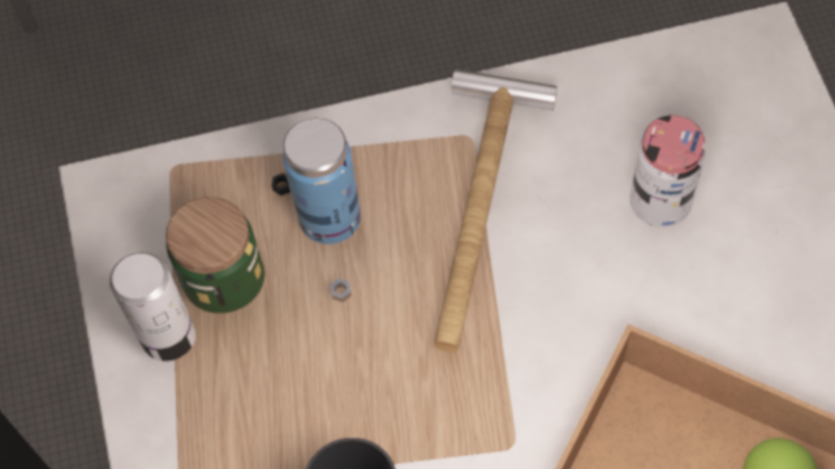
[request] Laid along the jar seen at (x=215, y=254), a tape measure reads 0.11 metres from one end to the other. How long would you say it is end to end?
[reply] 0.11 metres.
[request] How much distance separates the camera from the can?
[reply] Approximately 1.18 metres.
